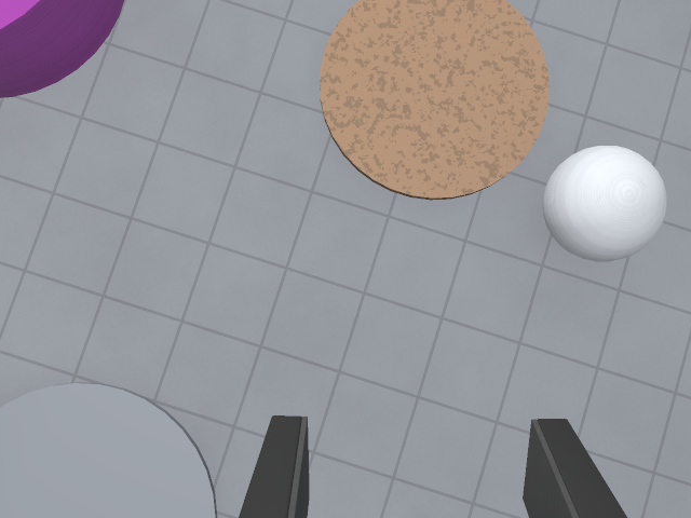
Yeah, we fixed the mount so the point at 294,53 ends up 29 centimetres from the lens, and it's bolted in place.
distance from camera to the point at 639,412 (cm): 28
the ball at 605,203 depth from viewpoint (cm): 24
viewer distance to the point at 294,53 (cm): 29
